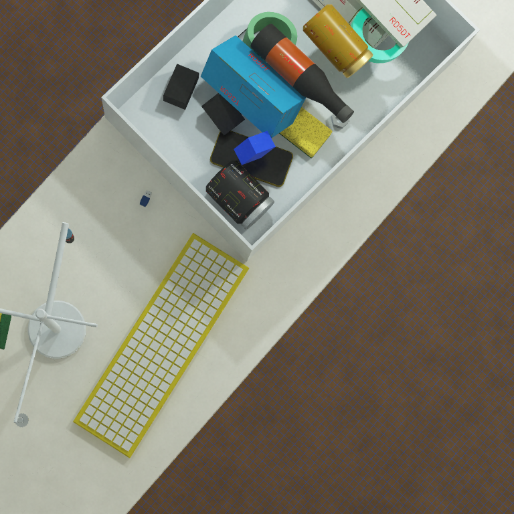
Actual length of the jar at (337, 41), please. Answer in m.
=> About 0.13 meters.
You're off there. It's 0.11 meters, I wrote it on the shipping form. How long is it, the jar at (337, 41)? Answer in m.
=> 0.11 meters.
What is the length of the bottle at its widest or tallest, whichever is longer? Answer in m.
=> About 0.2 meters.
